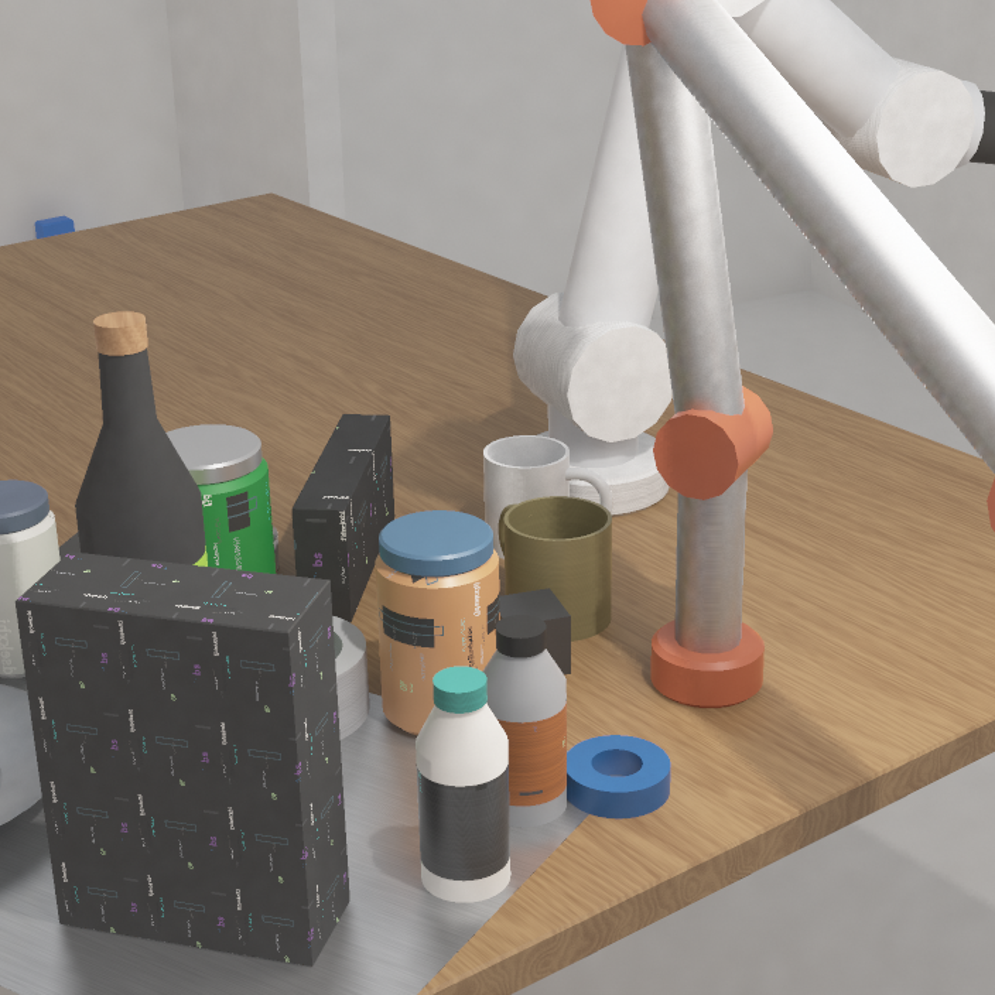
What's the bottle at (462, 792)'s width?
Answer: 51 mm
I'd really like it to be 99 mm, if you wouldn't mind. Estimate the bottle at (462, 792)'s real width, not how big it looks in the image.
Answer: 51 mm
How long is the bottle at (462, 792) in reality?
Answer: 138 mm
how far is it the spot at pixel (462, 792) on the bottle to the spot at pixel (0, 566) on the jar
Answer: 415 mm
